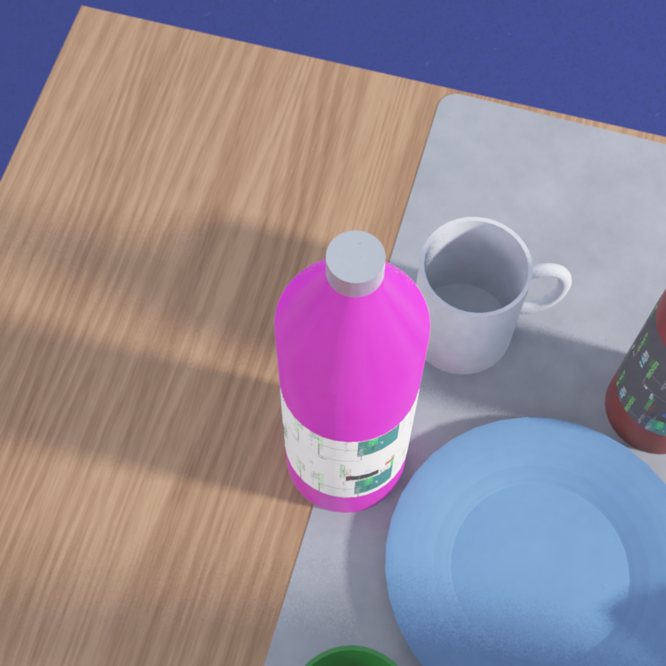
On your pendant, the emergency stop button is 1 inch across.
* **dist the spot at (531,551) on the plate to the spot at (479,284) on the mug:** 8 inches
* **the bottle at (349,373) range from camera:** 25 inches
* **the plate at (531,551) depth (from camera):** 33 inches
